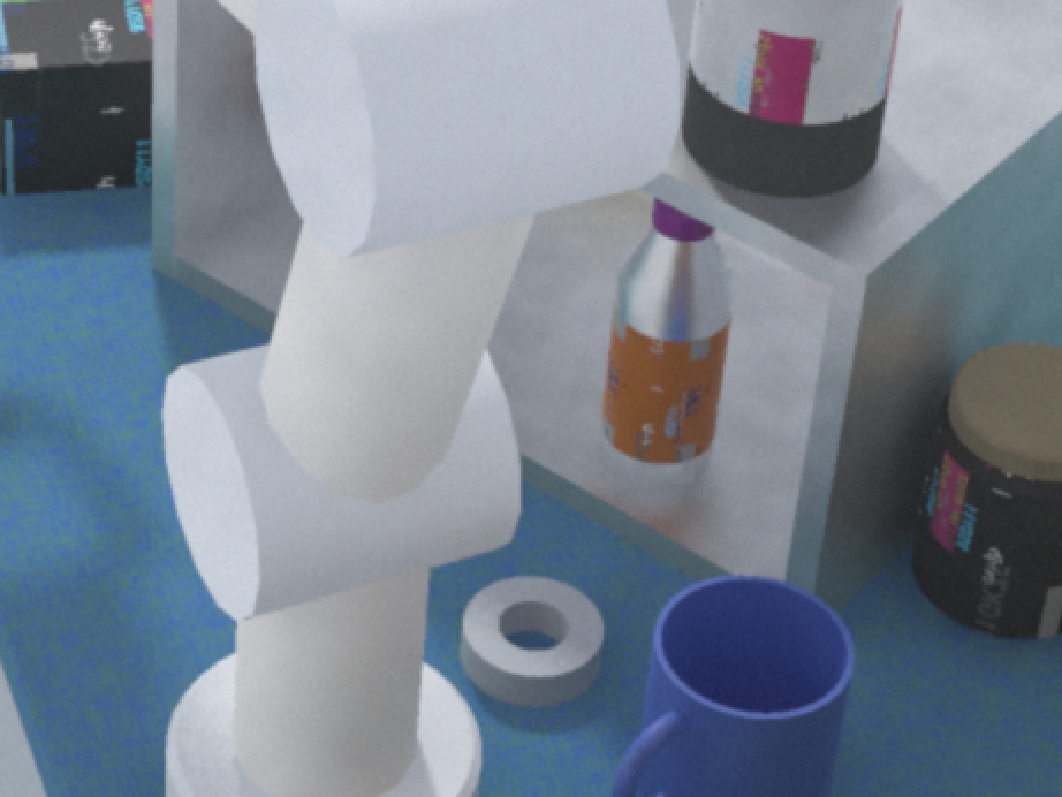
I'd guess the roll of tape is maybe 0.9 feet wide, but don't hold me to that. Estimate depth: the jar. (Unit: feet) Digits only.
4.9
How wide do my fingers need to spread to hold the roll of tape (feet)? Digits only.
0.2
